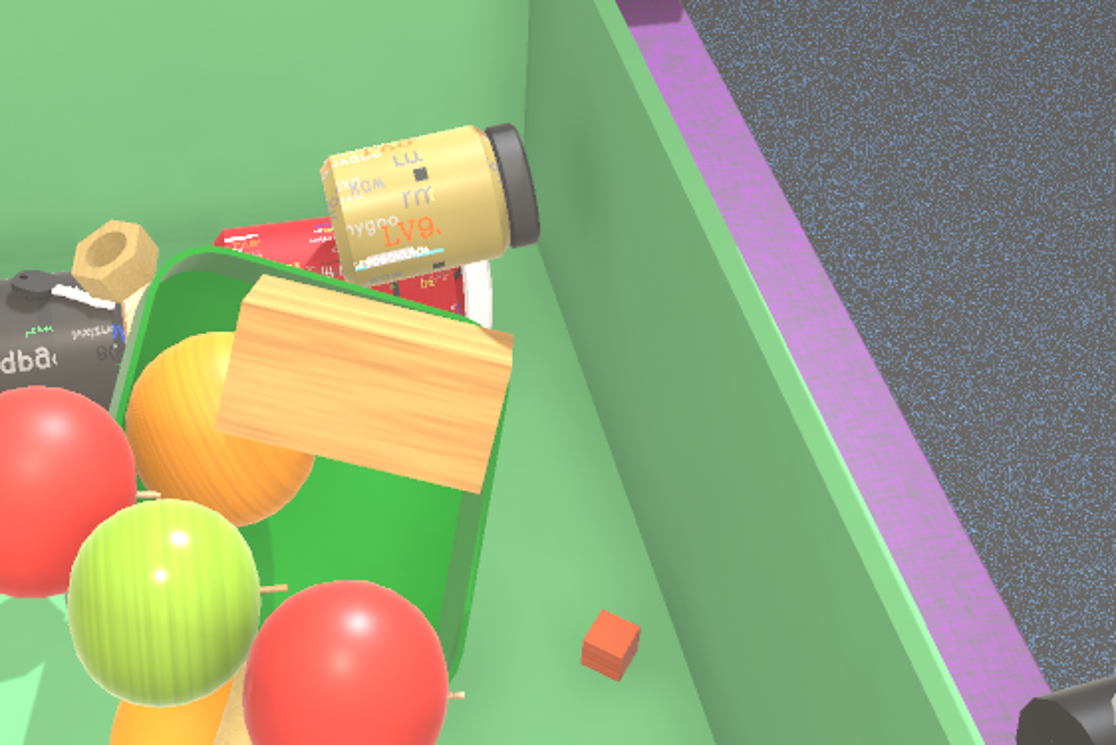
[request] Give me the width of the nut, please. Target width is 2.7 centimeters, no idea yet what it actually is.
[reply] My estimate is 3.5 centimeters.
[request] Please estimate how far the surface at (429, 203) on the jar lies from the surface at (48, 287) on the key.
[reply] The distance is about 19.1 centimeters.
